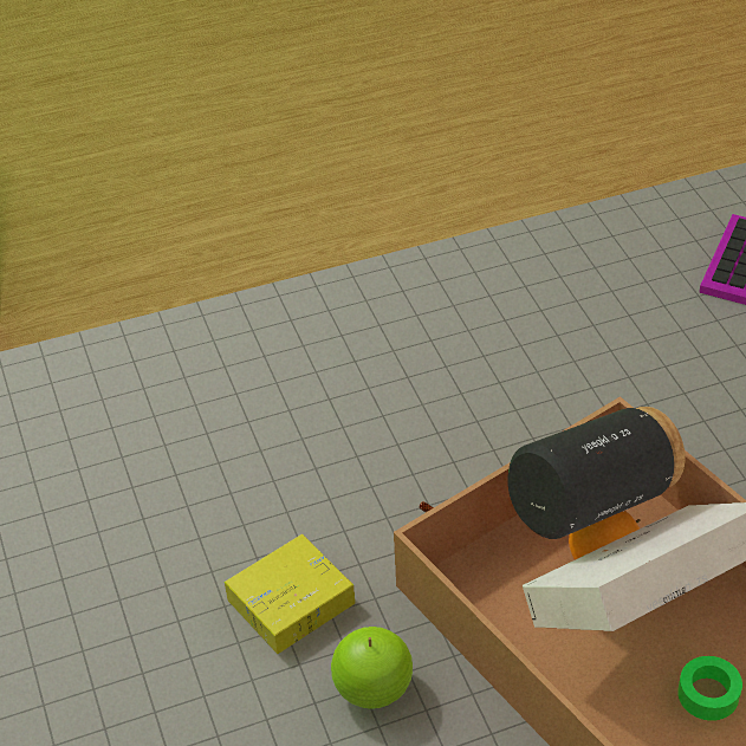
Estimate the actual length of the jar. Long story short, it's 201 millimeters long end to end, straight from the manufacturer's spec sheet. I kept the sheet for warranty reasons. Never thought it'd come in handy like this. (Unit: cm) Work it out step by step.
Actual size ≈ 20.1 cm, as given
So the length is 20.1 cm.
